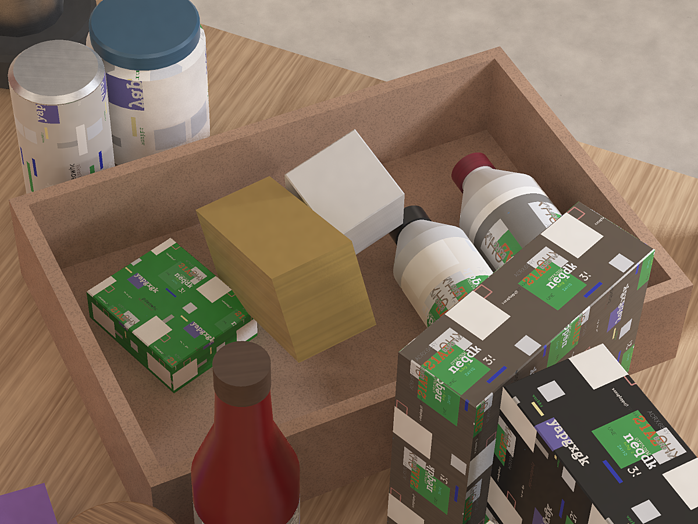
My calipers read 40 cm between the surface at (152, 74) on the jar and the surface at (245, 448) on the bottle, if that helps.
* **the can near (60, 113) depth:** 121.5 cm
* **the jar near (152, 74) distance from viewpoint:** 125.9 cm
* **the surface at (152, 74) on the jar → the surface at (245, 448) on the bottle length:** 40 cm
